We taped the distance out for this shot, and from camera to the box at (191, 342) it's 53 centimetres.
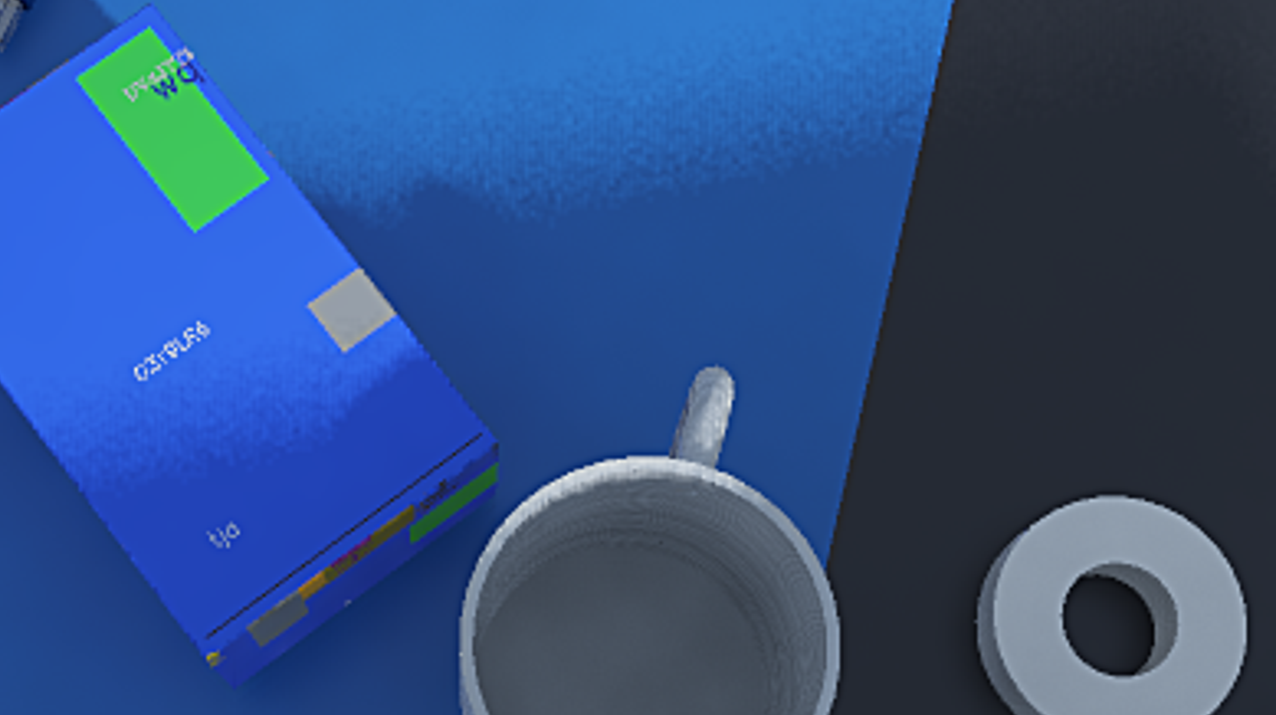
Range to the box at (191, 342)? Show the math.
Depth ≈ 53.0 cm (your figure)
Answer: 53.0 cm
